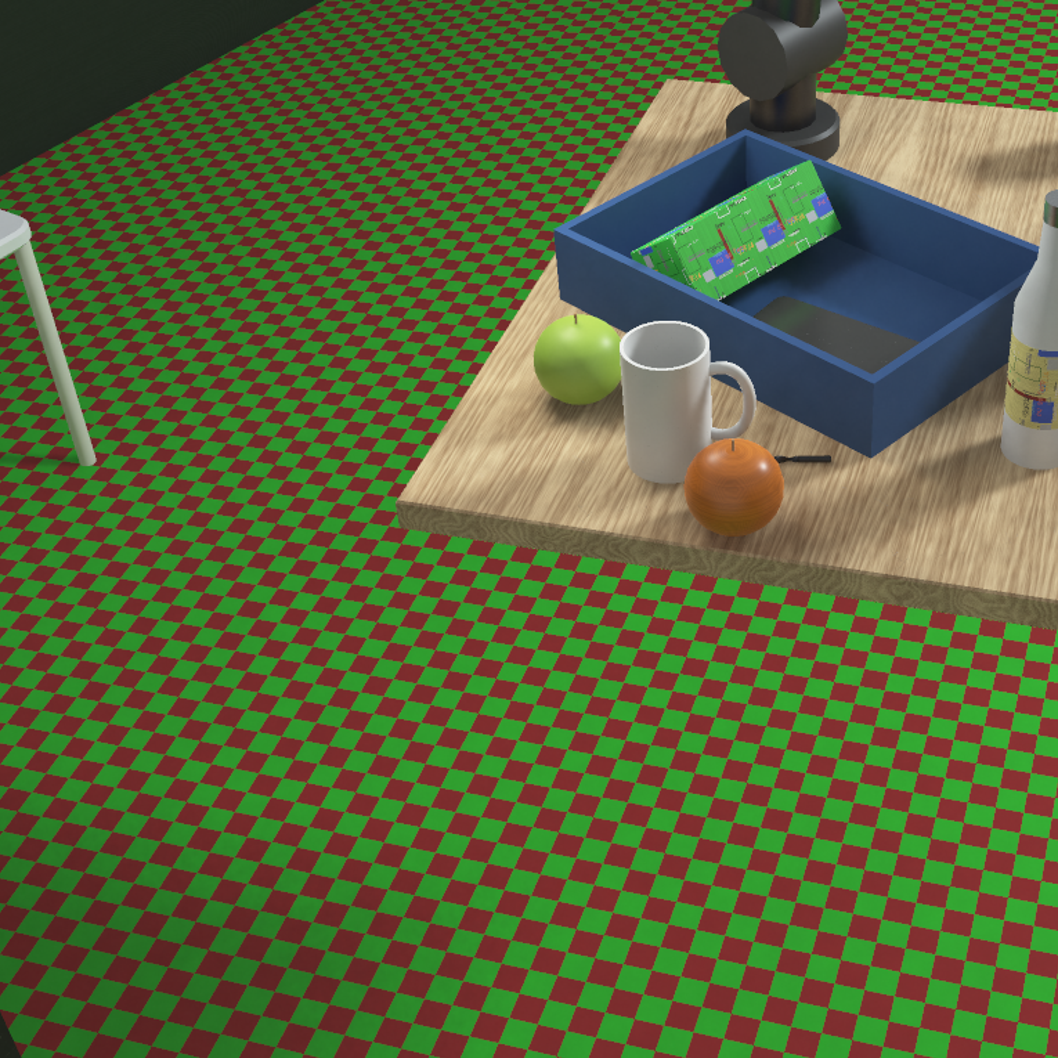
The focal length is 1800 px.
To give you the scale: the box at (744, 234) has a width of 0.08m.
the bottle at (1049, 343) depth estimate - 1.53m
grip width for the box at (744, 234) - 0.08m
